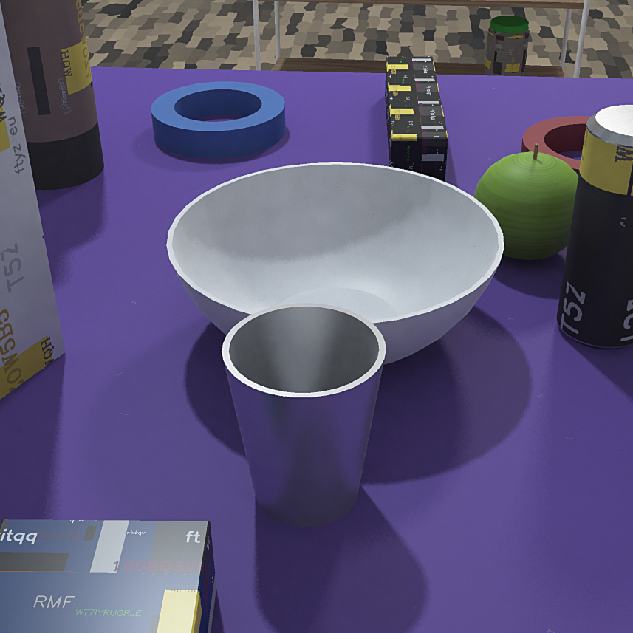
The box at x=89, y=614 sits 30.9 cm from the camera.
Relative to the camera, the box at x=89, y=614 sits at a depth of 30.9 cm.
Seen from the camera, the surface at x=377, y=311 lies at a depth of 51.5 cm.
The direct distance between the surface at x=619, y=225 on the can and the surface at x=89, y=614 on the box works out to 28.7 cm.
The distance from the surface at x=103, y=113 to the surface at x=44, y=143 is 13.8 cm.
